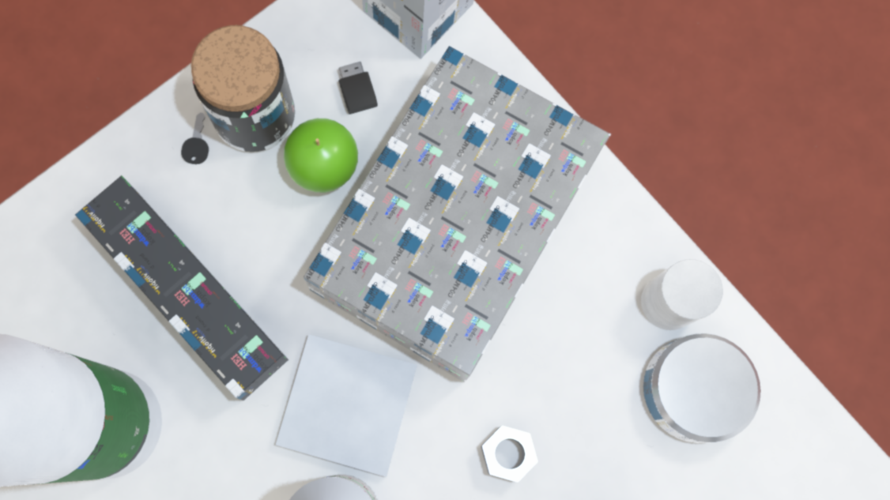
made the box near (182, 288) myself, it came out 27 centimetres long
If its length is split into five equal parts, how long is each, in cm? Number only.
5.4
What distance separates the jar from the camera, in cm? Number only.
93.9
